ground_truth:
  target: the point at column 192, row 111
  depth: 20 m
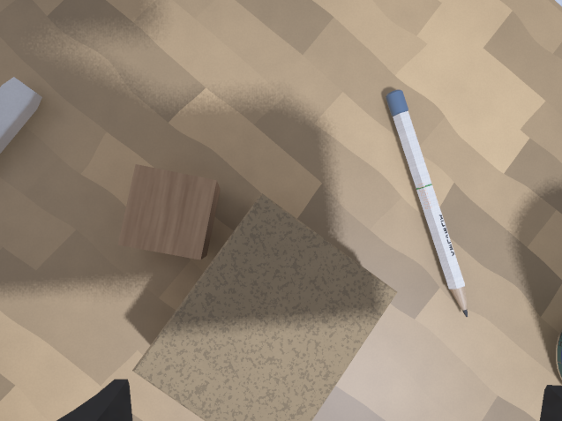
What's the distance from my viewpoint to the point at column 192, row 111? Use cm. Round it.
About 20 cm, going by the photo. Is 20 m a typo?
